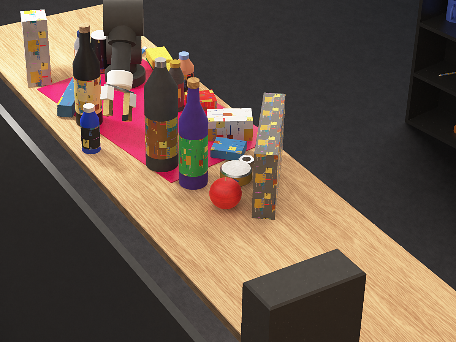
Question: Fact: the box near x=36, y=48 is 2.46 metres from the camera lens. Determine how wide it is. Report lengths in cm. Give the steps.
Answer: Depth = 246.0 cm (your figure)
Endpoints: (23, 49), (48, 46)
Apparent size = sqrt((48 - 23)^2 + (49 - 46)^2) = 25 px
Focal length ≈ 1090 px
Real size = depth * apparent size / focal length = 246.0 * 25 / 1090 = 5.6 cm
